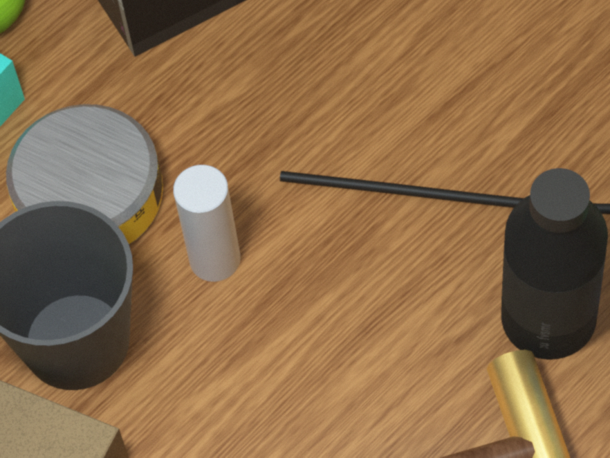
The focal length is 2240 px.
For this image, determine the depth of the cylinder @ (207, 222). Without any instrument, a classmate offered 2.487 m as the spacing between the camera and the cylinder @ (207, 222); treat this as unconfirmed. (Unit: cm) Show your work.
Actual size ≈ 2.8 cm
Opposite edges: (182, 228), (233, 218)
Size in the image = √((233 − 182)² + (228 − 218)²) = 52 px
Depth = focal length × actual size / size in the image = 2240 × 2.8 / 52 = 120.6 cm
